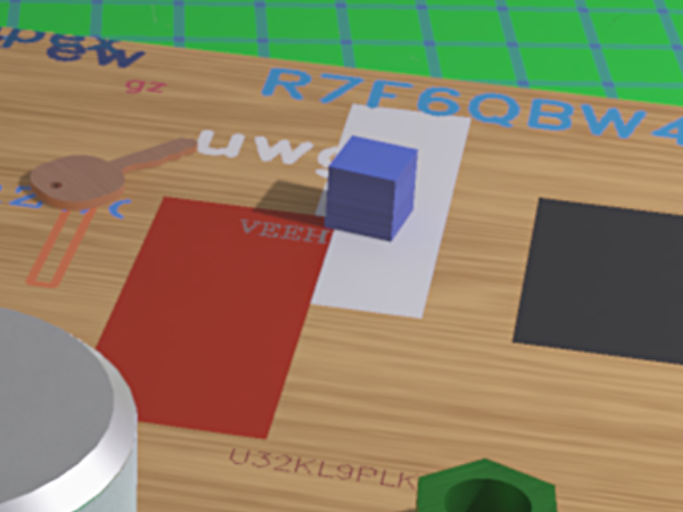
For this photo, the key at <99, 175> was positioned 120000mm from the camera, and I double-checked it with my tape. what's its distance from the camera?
About 707mm, going by the photo. Is 120000mm a typo?
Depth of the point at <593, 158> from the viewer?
739mm.
